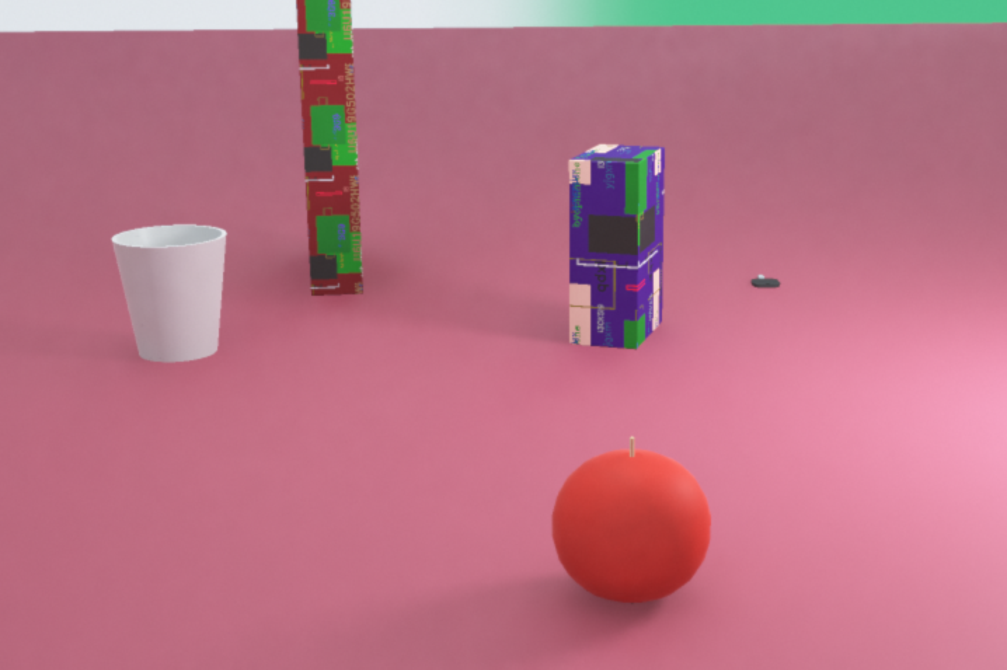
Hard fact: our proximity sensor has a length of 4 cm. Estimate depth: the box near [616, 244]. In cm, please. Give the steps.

Actual span: about 17.0 cm
Endpoints: (617, 146), (617, 346)
Apparent span = 346 - 146 = 200 px
Focal length: about 1440 px
Distance = focal length * actual span / apparent span = 1440 * 17.0 / 200 = 122.4 cm
